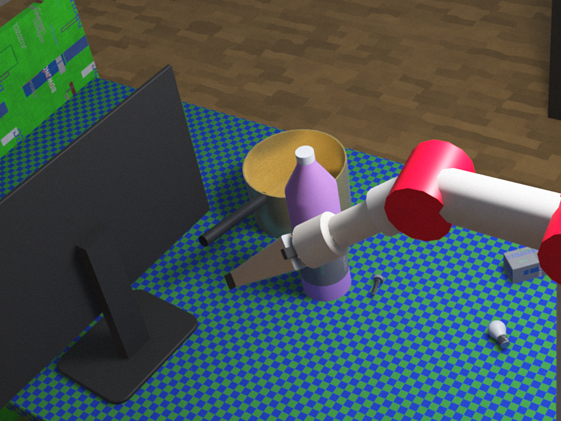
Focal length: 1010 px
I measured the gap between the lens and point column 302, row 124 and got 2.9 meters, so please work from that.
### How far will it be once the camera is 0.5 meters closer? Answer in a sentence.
That would be 2.4 meters.

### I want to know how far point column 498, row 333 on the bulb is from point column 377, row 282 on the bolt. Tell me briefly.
0.2 meters

